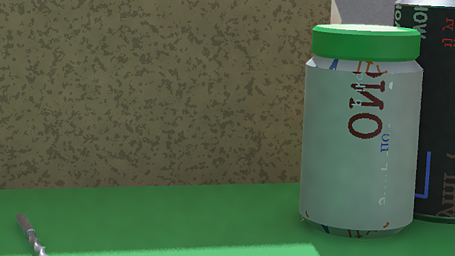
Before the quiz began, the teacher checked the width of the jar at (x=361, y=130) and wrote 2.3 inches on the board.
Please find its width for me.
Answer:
2.3 inches
